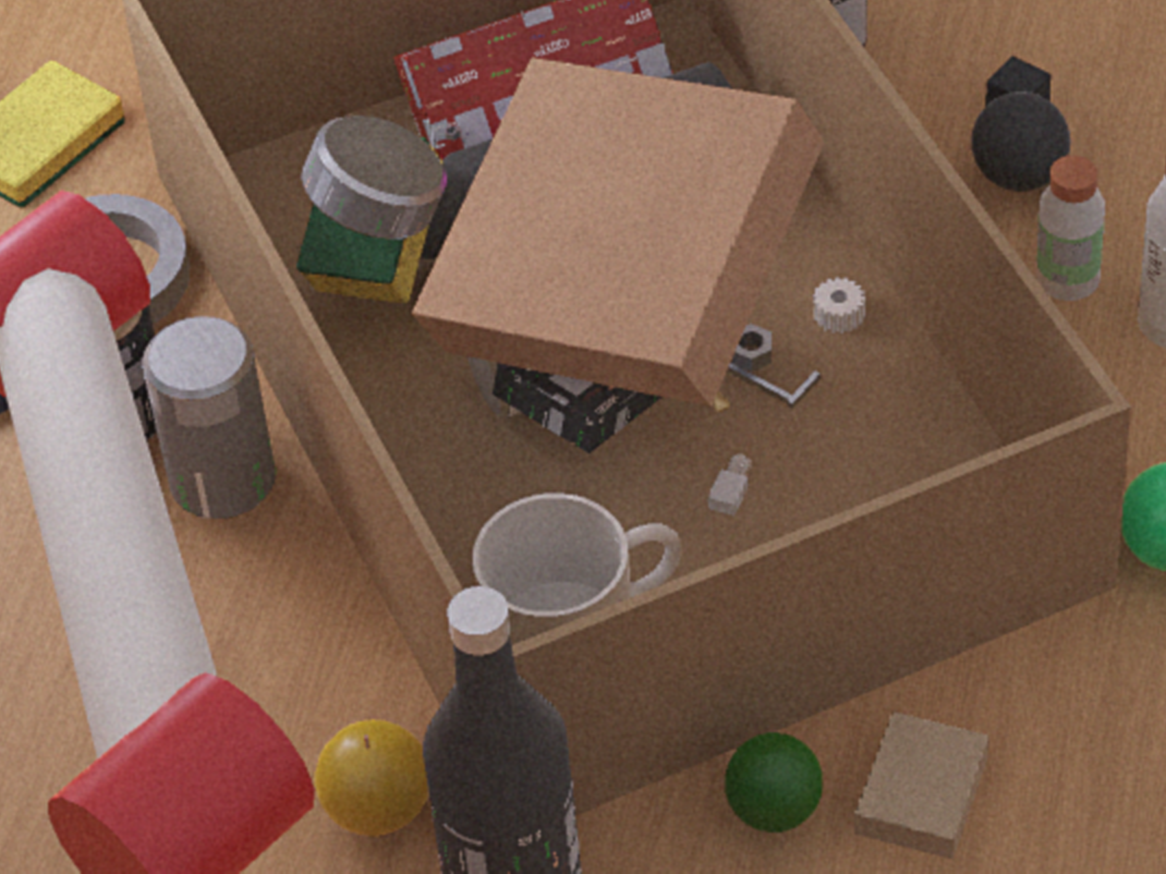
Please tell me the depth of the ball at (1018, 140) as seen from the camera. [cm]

roughly 238 cm

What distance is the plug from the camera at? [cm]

roughly 224 cm

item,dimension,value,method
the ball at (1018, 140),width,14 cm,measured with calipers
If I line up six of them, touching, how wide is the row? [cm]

84 cm

